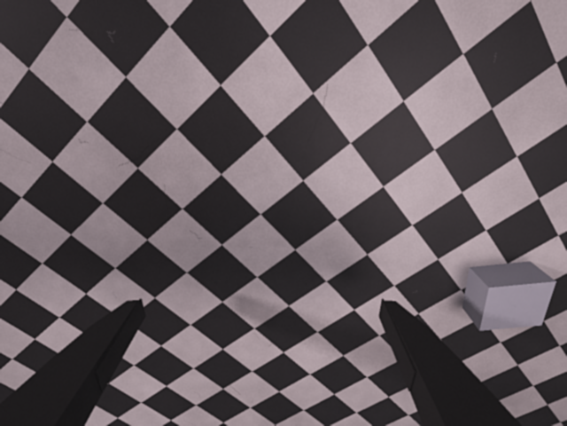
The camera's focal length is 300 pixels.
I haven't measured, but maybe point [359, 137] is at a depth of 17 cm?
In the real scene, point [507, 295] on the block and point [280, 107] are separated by 14 cm, point to point.
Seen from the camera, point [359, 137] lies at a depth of 13 cm.
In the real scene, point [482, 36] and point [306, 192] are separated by 9 cm, point to point.
